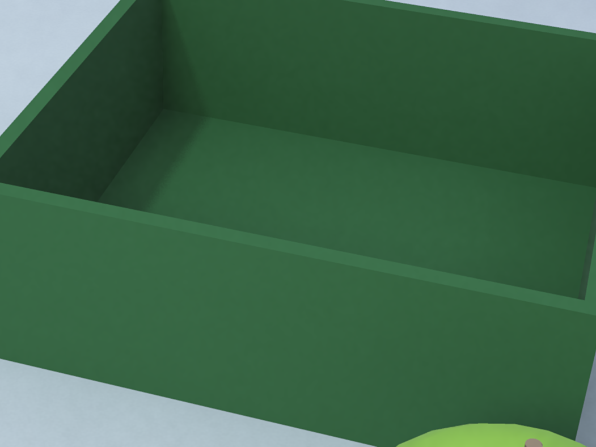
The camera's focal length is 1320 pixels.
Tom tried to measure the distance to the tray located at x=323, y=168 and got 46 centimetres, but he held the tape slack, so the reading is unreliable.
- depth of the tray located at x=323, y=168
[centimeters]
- 36 centimetres
